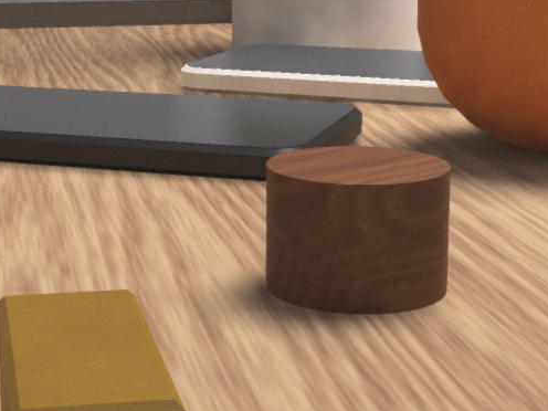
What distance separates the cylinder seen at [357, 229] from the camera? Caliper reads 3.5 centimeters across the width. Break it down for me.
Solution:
Physical size ≈ 3.5 cm (as stated)
Endpoints: (266, 230), (448, 230)
Size in the image = 448 - 266 = 182 px
Focal length ≈ 1380 px
Distance = focal length · physical size / size in the image = 1380 · 3.5 / 182 = 26.5 cm
